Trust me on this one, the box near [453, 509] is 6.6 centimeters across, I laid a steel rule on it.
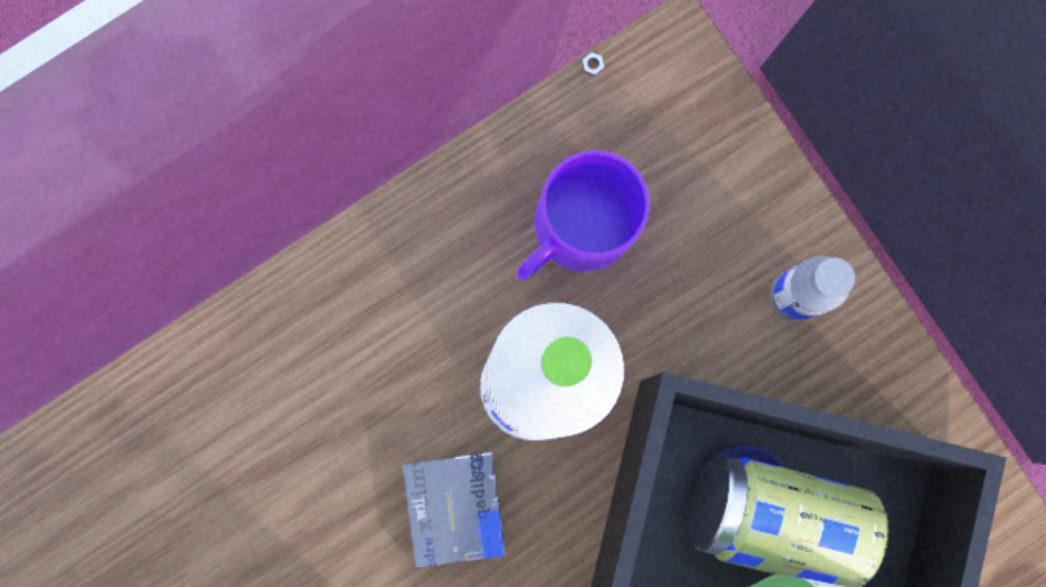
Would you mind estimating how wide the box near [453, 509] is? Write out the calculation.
Actual span: about 6.6 cm (from the question)
So the width is 6.6 cm.
